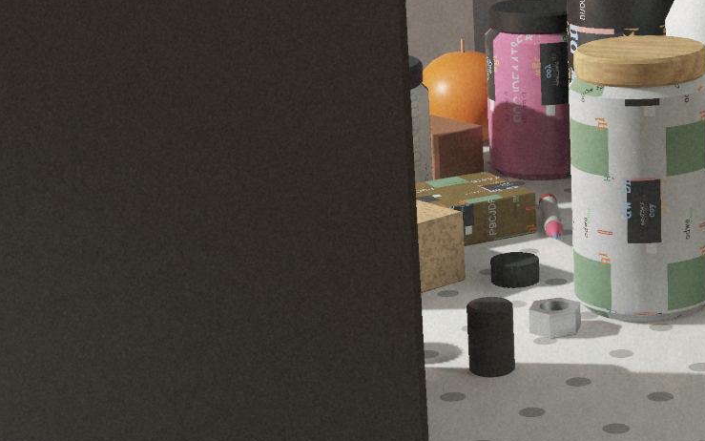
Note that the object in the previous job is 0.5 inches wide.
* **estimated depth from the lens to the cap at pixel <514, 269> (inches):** 42.9
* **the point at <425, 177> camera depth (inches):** 49.4
